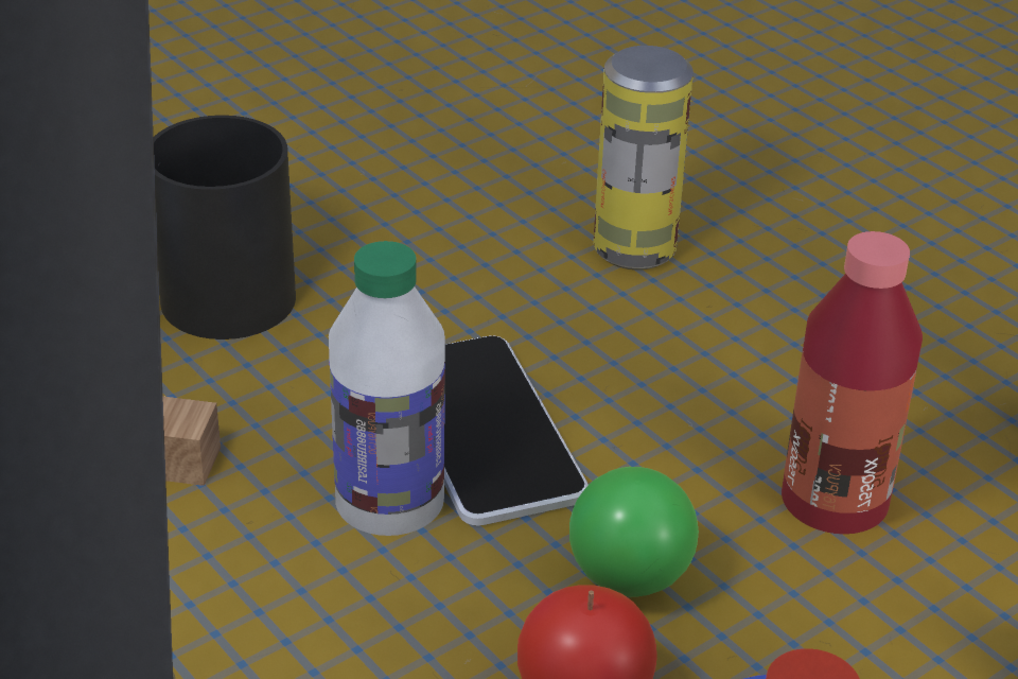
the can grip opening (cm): 5.2
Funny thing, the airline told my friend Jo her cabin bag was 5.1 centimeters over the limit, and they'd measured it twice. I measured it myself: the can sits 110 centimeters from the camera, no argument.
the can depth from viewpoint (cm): 110
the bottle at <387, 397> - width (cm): 5.6
